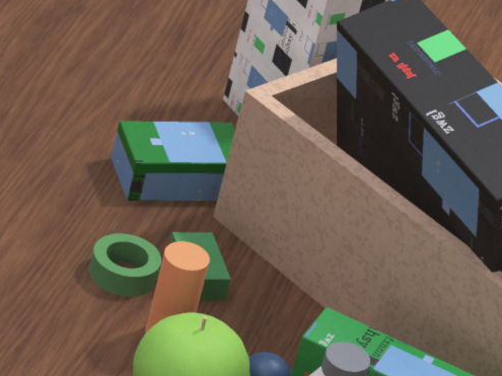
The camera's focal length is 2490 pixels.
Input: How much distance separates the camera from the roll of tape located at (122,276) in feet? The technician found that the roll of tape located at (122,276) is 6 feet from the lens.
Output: 6 feet
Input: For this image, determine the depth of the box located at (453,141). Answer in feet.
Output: ~6 feet
